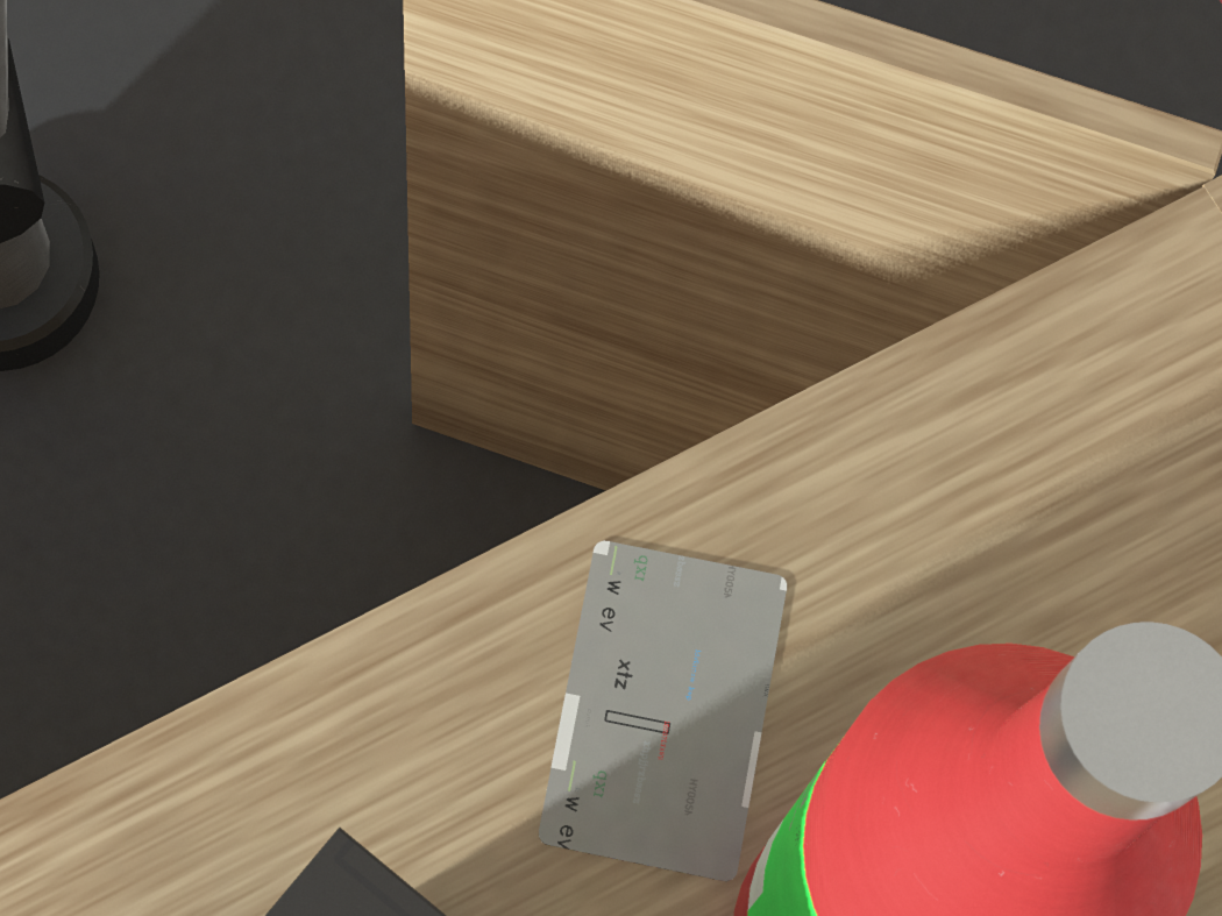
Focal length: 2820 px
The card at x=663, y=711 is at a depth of 767mm.
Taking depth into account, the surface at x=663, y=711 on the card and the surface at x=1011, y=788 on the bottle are 267mm apart.
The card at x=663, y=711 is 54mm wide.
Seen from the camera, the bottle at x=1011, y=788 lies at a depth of 505mm.
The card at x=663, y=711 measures 54mm across.
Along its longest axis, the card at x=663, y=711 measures 86mm.
